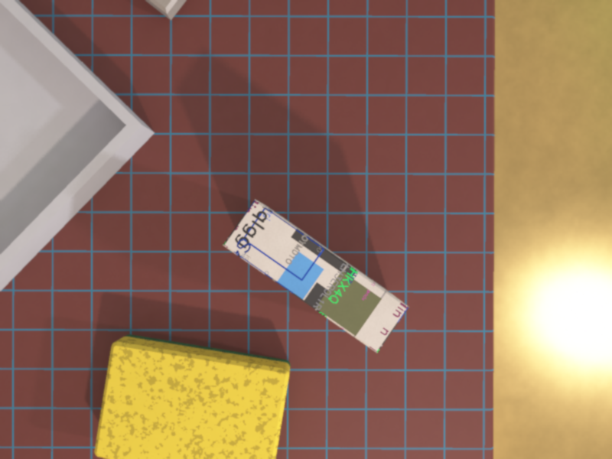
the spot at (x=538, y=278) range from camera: 998 mm
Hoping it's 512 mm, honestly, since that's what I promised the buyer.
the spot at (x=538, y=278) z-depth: 998 mm
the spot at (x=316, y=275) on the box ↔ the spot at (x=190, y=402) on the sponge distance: 115 mm
